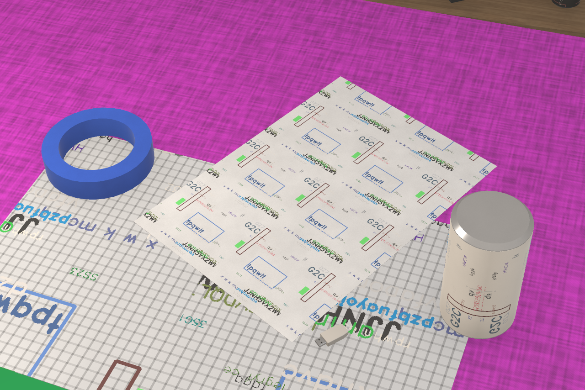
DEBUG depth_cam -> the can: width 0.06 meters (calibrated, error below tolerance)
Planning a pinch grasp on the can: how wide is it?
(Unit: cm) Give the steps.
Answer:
Physical size = 6.0 cm (given)
There's nothing to calculate: the width is 6.0 cm.
